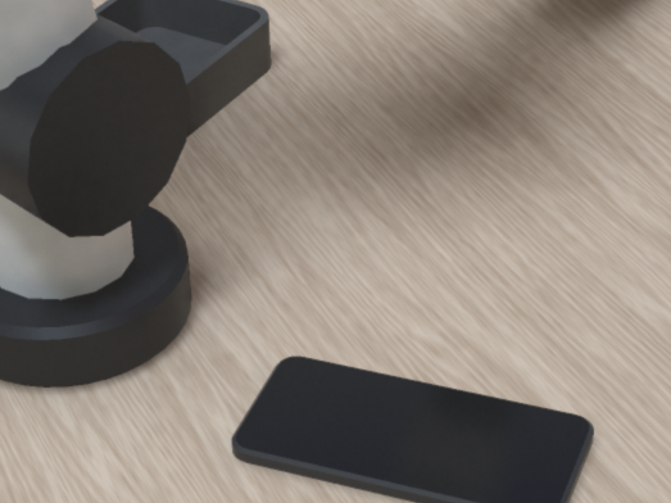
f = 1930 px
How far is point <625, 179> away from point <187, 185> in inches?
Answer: 9.1in
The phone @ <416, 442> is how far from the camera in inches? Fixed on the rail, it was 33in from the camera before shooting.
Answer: 33in
